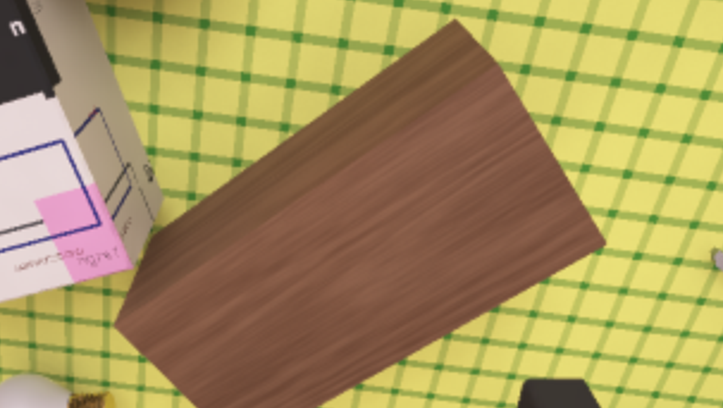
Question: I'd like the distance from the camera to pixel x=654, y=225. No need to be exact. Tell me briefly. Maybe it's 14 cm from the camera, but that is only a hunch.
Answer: Pixel x=654, y=225 has a depth from the camera of 22 cm.

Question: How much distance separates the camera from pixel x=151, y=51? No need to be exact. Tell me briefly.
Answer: The distance from the camera to pixel x=151, y=51 is 19 cm.

